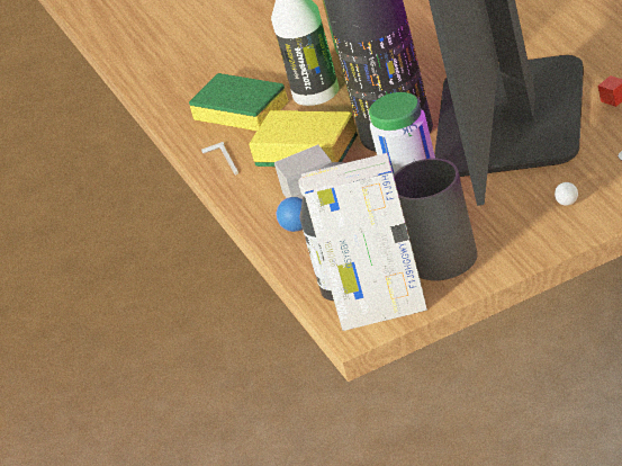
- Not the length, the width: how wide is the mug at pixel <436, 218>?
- 7 centimeters
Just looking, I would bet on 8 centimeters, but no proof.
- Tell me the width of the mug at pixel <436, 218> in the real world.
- 7 centimeters
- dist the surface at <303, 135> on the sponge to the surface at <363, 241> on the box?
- 36 centimeters
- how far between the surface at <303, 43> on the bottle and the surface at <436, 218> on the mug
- 43 centimeters
